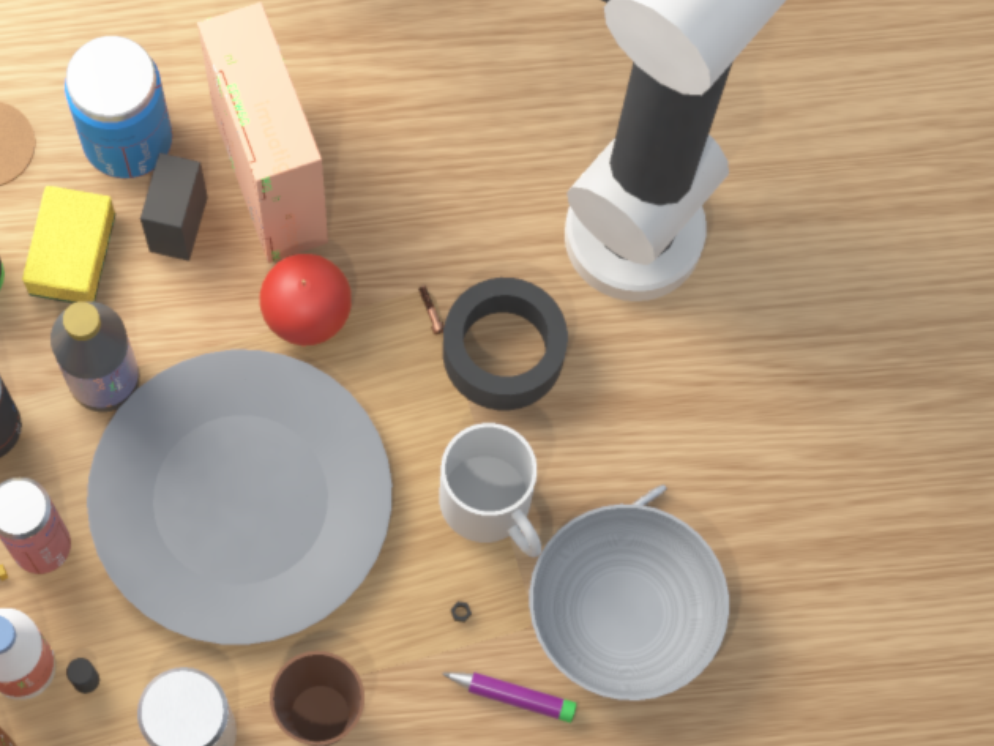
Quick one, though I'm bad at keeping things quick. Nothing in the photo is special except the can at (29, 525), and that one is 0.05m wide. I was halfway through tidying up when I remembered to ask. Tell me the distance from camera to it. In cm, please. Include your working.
Actual size = 5.0 cm (from the question)
Edges: (4, 542), (55, 508)
Size in the image = sqrt((55 - 4)^2 + (542 - 508)^2) = 61 px
Focal length ≈ 2320 px
Distance = focal length * actual size / size in the image = 2320 * 5.0 / 61 = 190.2 cm
